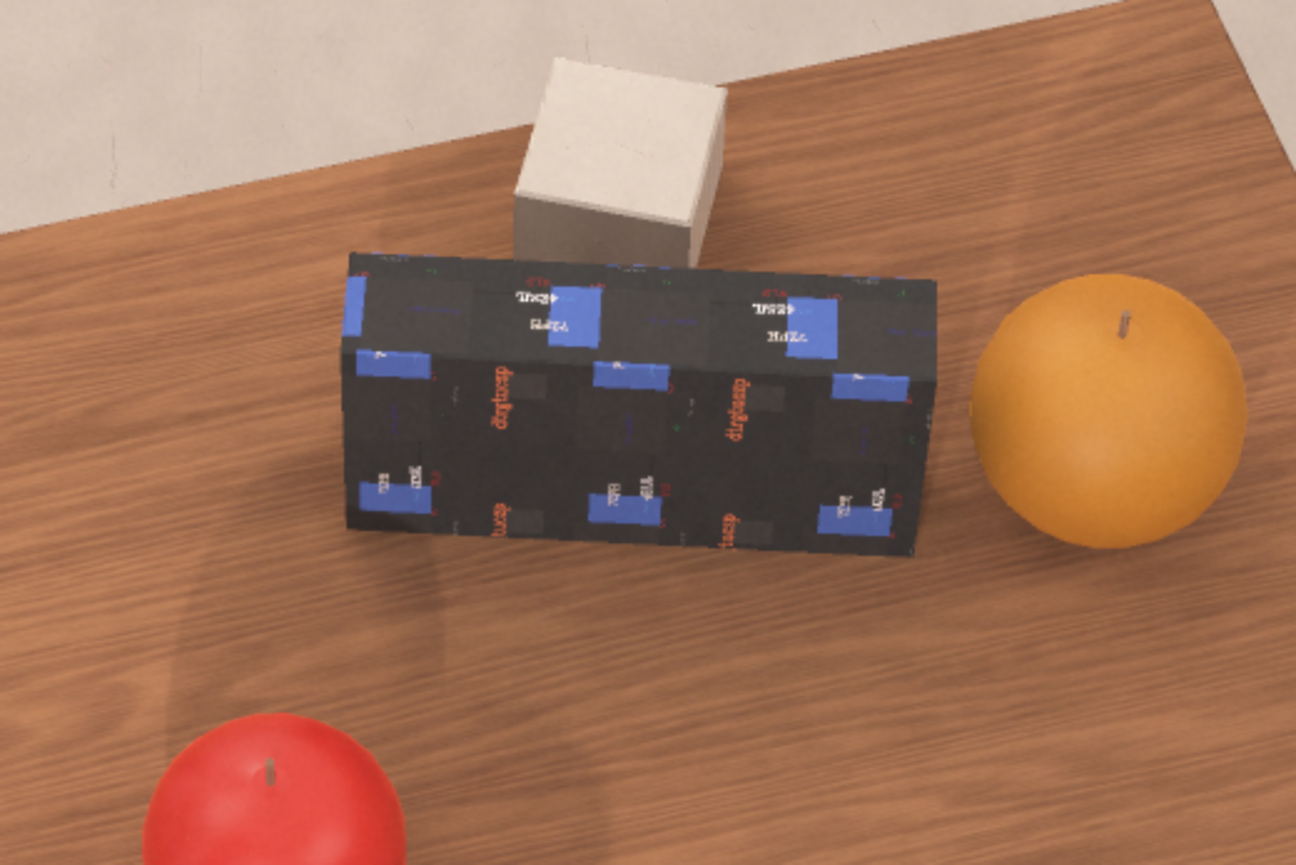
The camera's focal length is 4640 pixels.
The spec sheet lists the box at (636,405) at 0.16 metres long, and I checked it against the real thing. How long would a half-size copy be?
0.08 metres

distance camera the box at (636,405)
1.26 metres

